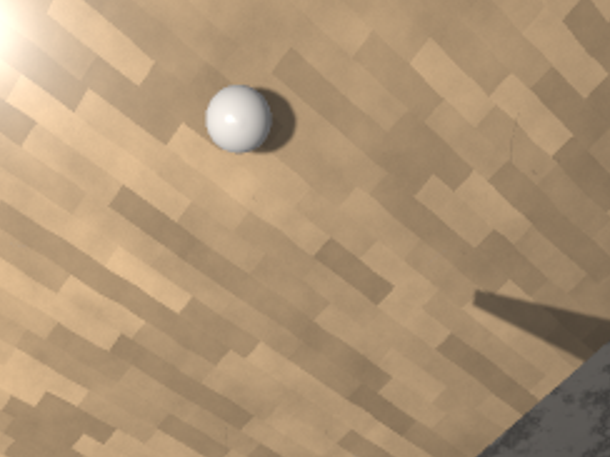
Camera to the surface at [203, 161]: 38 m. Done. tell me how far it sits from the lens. 38 m can't be right. It looks like about 37.5 cm.
